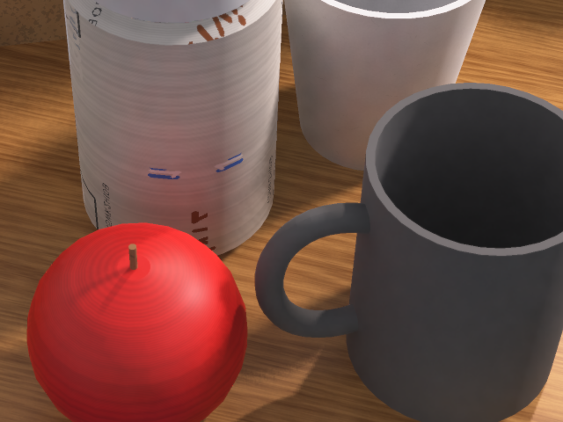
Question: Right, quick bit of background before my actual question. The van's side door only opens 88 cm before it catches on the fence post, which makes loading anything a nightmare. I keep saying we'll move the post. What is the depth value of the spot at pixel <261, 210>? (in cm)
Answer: 55.8

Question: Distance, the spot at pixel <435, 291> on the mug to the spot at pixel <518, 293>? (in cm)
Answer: 2.6

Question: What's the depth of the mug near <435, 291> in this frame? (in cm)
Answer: 46.1

